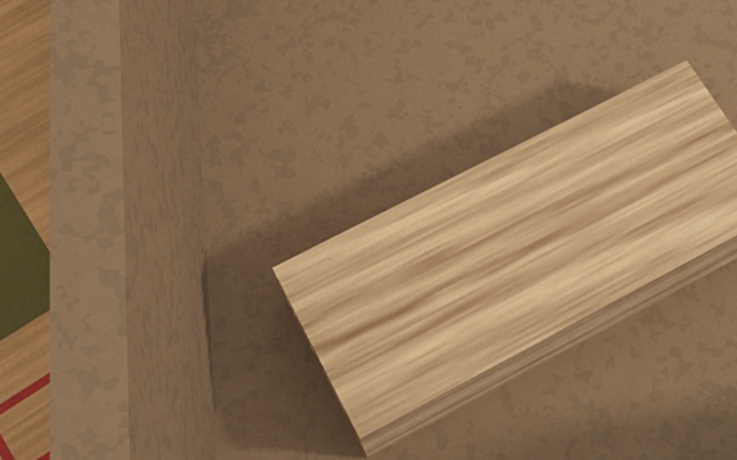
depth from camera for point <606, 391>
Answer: In camera coordinates, point <606, 391> has a depth of 10.2 inches.
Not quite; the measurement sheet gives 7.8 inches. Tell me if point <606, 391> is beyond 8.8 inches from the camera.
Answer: No
